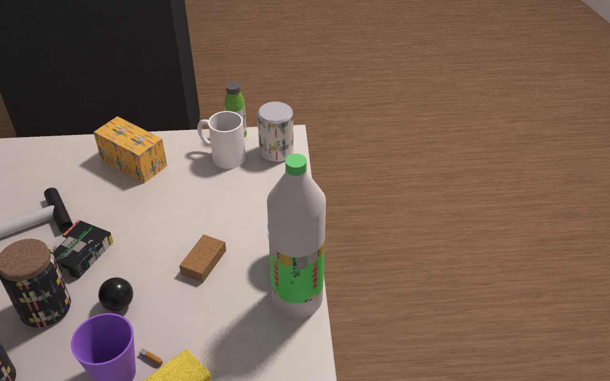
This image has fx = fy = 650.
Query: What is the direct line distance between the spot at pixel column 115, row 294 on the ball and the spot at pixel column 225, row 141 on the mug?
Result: 399 mm
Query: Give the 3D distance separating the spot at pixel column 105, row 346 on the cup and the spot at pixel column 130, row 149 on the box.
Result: 434 mm
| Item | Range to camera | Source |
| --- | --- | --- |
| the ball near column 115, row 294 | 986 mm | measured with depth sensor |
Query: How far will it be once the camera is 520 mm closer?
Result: 466 mm
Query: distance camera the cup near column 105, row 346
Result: 939 mm
